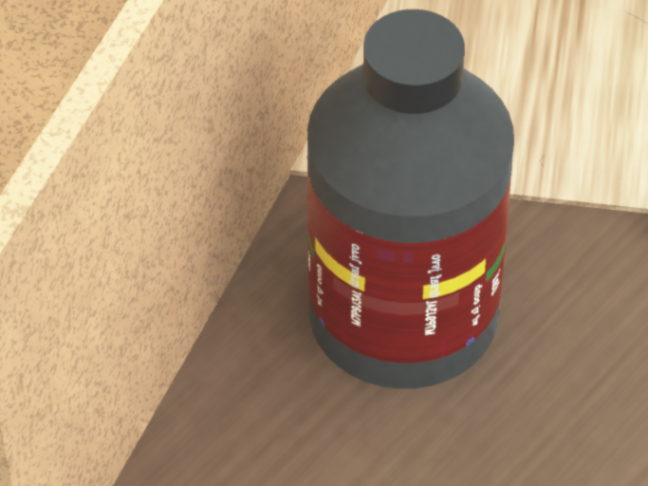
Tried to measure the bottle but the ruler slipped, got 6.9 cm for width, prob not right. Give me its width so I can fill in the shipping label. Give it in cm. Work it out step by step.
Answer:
Depth ~ 79.4 cm
Edges: (307, 198), (509, 198)
Apparent size = 509 - 307 = 202 px
Focal length ~ 2570 px
Real size = depth * apparent size / focal length = 79.4 * 202 / 2570 = 6.2 cm
